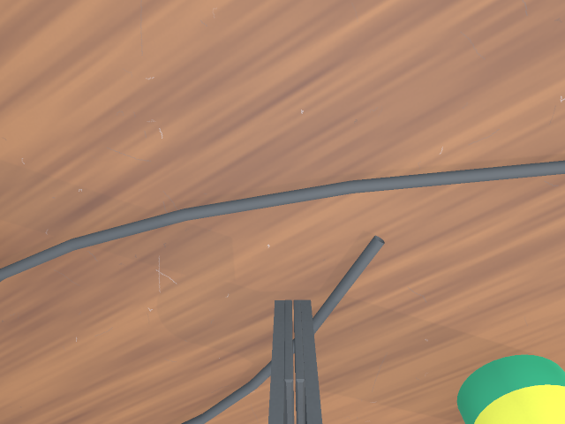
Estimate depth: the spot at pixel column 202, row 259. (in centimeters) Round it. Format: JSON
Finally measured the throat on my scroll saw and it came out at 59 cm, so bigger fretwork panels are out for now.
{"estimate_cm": 14}
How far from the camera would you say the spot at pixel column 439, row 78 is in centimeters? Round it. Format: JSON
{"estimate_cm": 11}
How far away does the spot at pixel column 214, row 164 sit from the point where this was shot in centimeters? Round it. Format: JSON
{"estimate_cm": 12}
